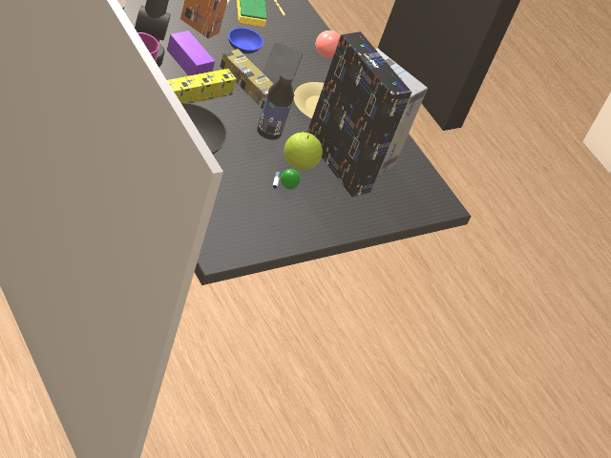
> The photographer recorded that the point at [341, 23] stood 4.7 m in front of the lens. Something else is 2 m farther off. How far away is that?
6.7 m
